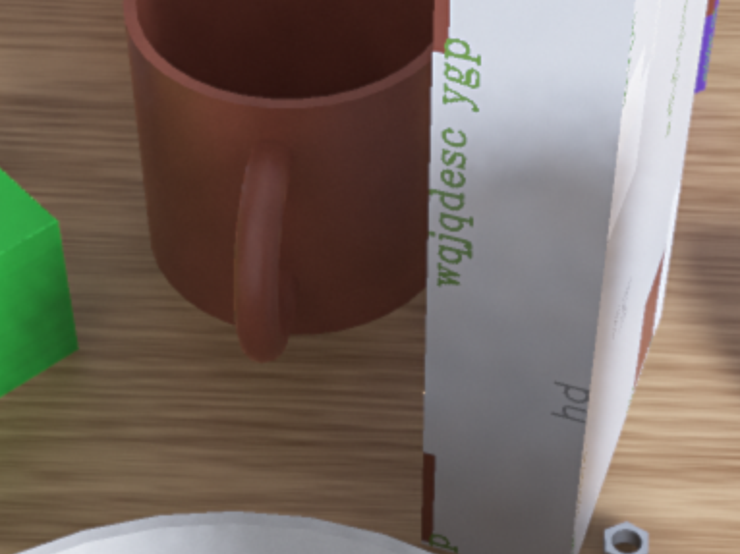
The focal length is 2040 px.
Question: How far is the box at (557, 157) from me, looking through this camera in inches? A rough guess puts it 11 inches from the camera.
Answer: 14.4

